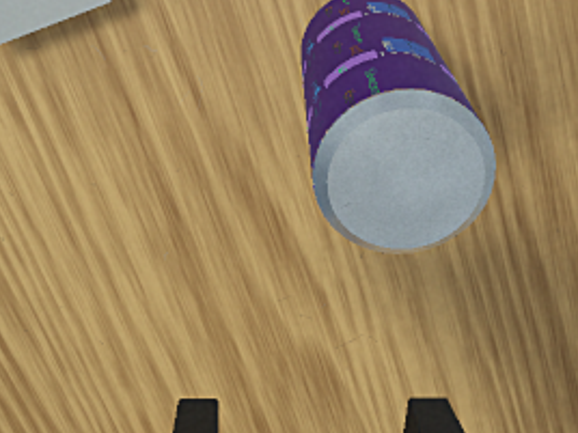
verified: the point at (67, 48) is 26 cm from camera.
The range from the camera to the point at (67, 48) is 26 cm.
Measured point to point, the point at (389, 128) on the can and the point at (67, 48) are 13.3 cm apart.
